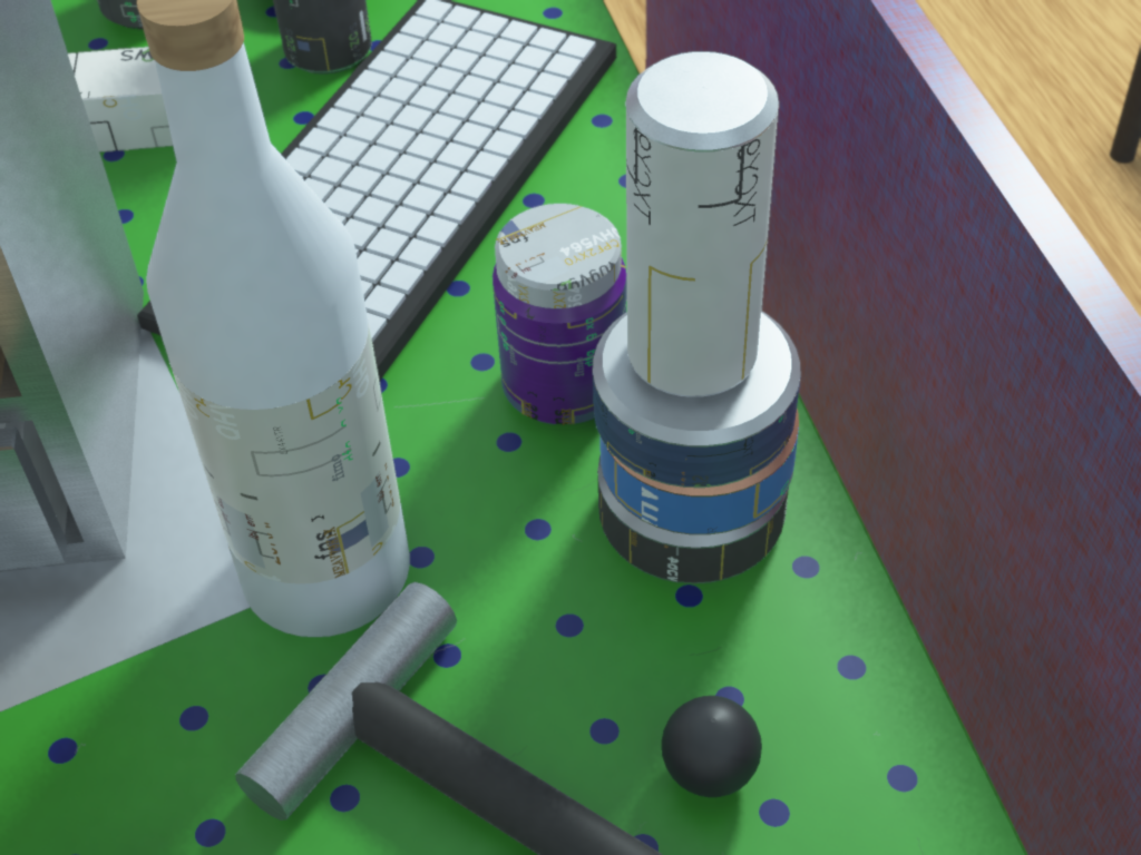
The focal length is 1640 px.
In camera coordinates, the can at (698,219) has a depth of 22.8 inches.
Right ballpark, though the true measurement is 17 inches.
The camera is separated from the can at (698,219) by 17 inches.
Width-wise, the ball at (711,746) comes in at 1.1 inches.
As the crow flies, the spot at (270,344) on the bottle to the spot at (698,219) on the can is 4.6 inches.
